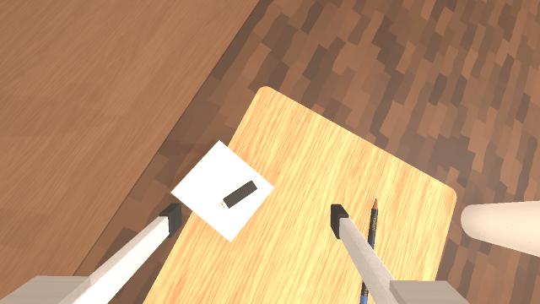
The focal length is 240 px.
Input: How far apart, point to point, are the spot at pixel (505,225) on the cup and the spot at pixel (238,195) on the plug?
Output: about 35 centimetres
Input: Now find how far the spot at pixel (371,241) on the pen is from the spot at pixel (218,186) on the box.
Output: about 23 centimetres
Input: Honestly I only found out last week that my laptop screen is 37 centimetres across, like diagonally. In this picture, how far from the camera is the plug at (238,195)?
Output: about 30 centimetres
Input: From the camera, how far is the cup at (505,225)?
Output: about 32 centimetres
